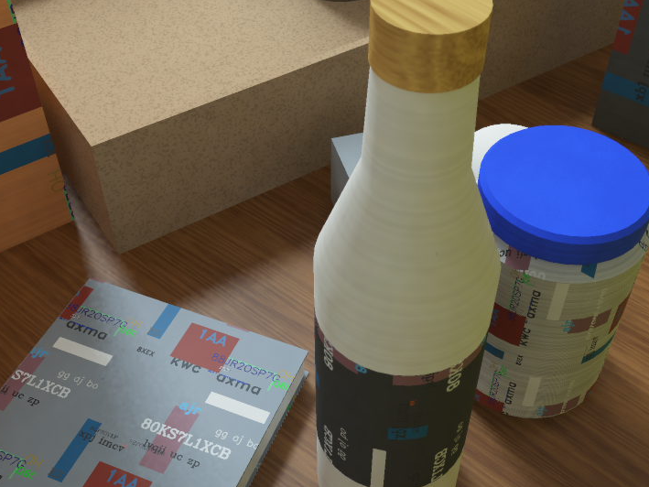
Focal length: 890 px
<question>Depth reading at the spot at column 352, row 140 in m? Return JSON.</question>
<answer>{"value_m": 0.469}</answer>
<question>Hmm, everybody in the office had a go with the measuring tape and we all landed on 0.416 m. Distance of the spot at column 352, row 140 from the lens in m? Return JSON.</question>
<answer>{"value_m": 0.416}</answer>
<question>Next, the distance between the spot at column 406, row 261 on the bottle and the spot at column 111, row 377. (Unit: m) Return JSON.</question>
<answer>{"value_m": 0.173}</answer>
